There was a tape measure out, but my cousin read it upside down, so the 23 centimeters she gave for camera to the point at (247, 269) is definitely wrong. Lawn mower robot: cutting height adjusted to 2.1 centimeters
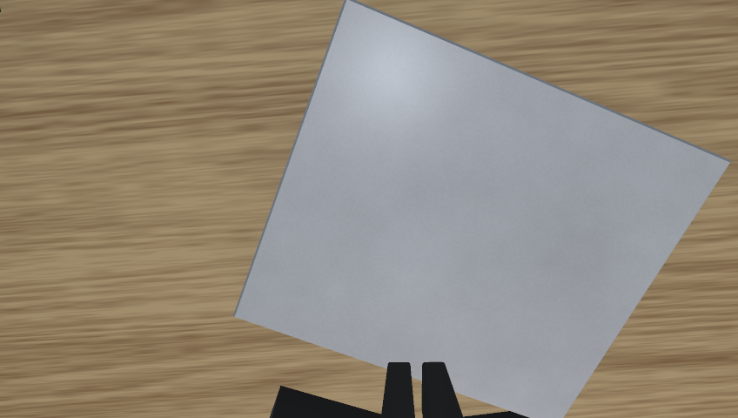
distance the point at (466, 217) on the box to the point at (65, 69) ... 16.9 centimeters.
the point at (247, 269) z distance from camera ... 23.3 centimeters.
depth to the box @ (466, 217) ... 18.7 centimeters.
